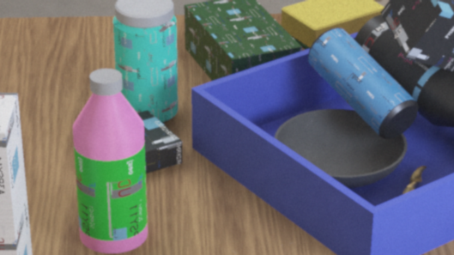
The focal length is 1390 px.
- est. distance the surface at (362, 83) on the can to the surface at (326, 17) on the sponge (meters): 0.29
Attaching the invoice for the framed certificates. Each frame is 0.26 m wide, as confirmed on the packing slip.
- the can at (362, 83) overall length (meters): 0.14
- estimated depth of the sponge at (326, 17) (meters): 1.74
